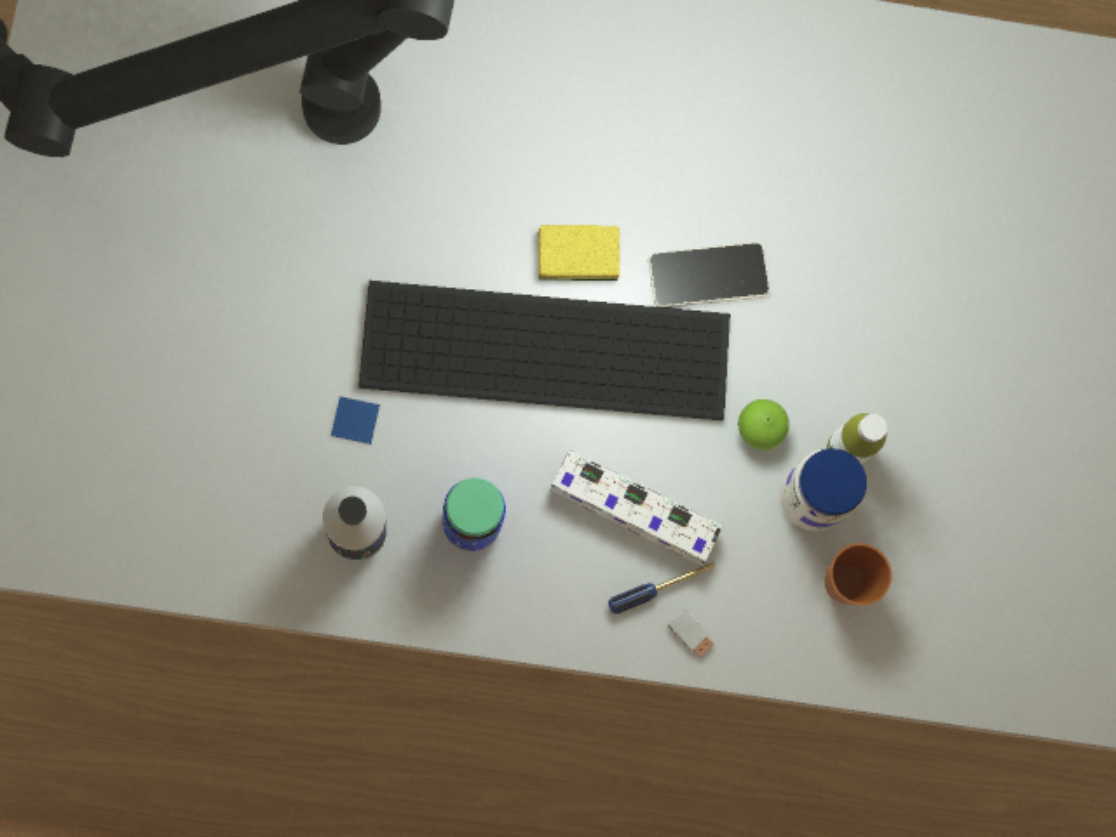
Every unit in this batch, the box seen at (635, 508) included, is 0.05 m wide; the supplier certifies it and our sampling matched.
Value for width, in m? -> 0.05
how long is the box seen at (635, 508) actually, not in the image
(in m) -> 0.19
